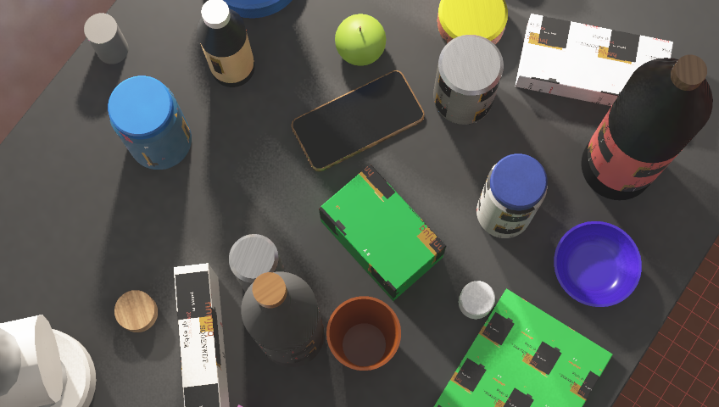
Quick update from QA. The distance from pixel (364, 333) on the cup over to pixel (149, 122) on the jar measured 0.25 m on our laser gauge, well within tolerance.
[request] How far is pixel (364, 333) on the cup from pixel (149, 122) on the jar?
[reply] Pixel (364, 333) on the cup and pixel (149, 122) on the jar are 0.25 m apart.
